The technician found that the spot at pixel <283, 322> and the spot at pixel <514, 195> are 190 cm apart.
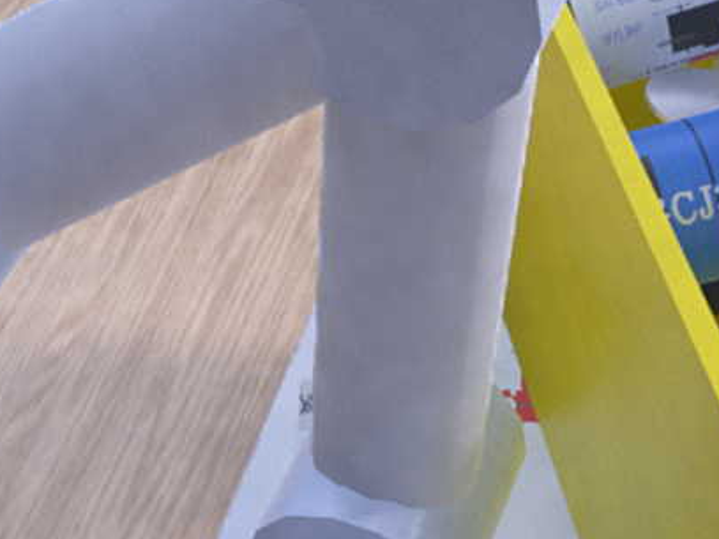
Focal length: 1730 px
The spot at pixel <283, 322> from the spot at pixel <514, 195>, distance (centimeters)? 190
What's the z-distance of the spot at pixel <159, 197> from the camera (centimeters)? 294.1
